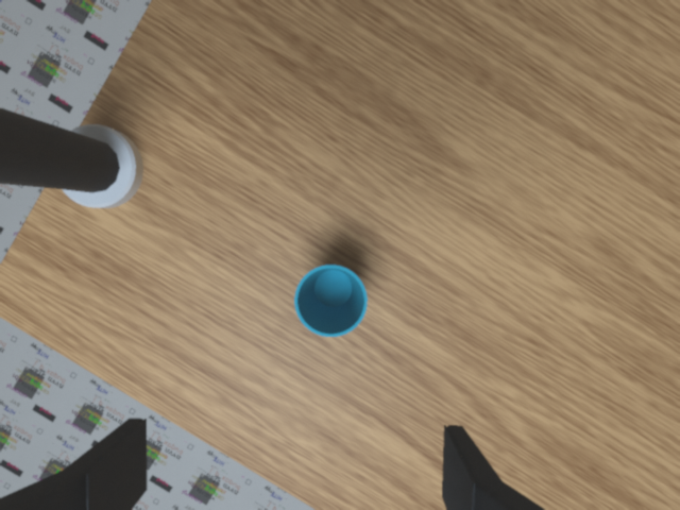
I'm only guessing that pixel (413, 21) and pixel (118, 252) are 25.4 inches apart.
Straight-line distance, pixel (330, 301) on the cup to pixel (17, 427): 62.2 inches.
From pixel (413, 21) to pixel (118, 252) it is 16.5 inches.
